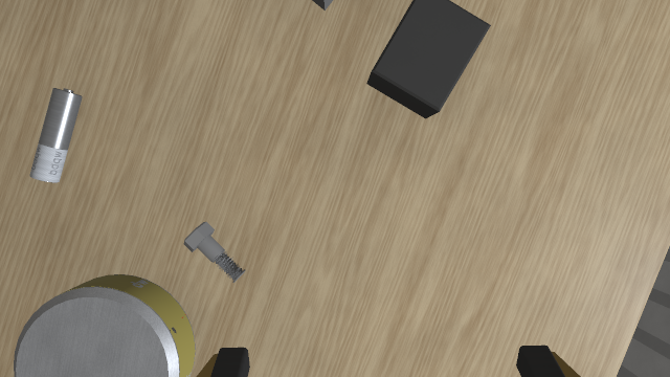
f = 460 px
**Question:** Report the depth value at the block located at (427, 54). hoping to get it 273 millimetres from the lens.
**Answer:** around 220 millimetres

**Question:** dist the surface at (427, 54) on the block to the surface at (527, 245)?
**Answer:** around 124 millimetres

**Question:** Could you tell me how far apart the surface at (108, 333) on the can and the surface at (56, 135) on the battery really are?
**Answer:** around 108 millimetres

